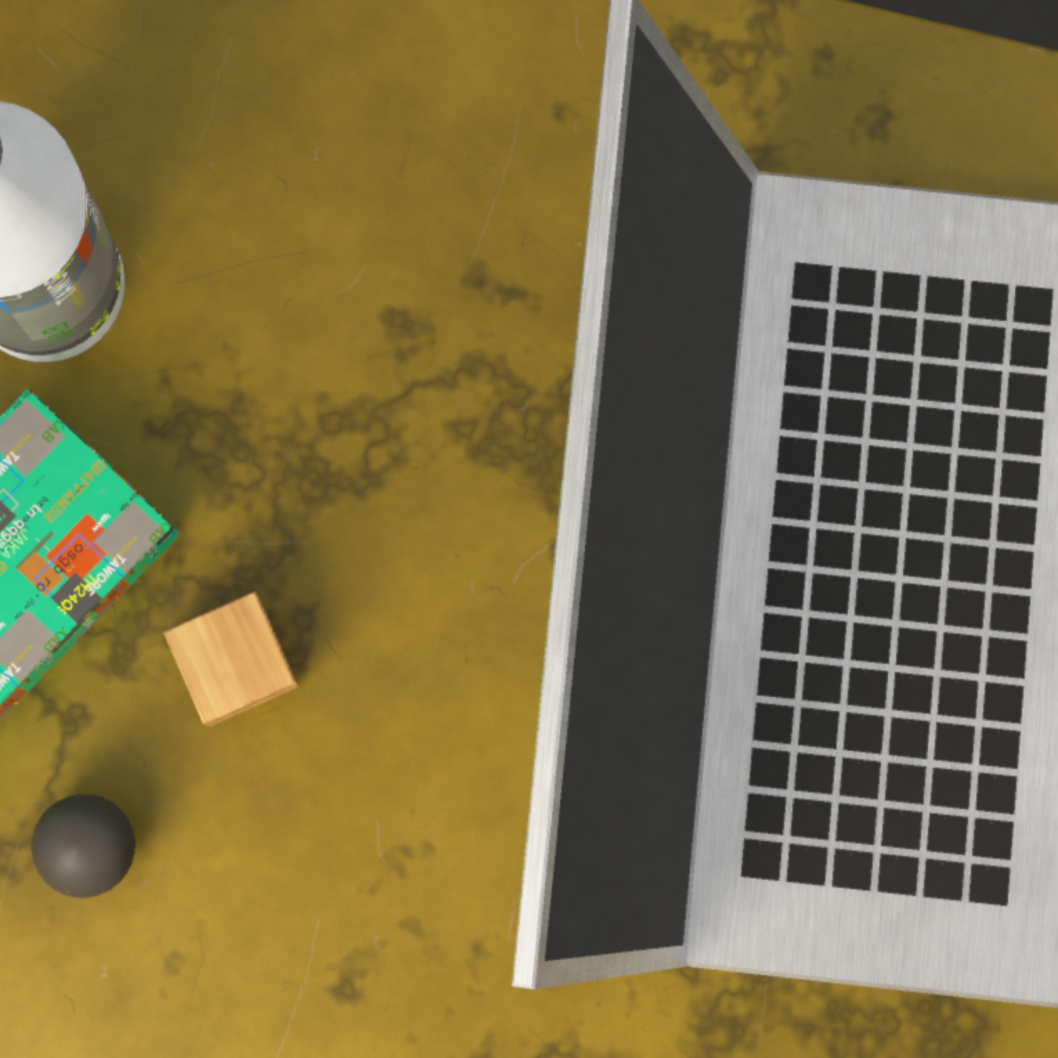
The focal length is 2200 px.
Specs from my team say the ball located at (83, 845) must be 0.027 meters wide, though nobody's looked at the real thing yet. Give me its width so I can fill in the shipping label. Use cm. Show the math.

Depth ≈ 89.8 cm
Endpoints: (32, 845), (134, 845)
Span in pixels = 134 - 32 = 102 px
Physical span = depth × span in pixels / focal length = 89.8 × 102 / 2200 = 4.2 cm
